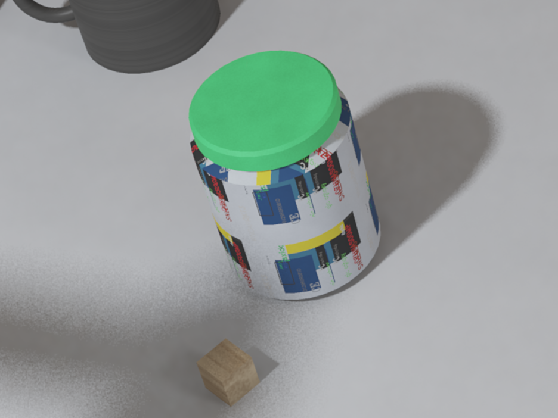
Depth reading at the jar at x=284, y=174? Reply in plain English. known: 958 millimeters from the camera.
The z-distance from the camera to the jar at x=284, y=174 is 958 millimeters.

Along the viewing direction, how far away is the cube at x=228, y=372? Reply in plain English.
The cube at x=228, y=372 has a depth from the camera of 972 millimeters.

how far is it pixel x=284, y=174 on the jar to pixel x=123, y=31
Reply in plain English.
From pixel x=284, y=174 on the jar to pixel x=123, y=31 it is 202 millimeters.

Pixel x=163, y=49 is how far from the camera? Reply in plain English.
Pixel x=163, y=49 is at a depth of 1138 millimeters.

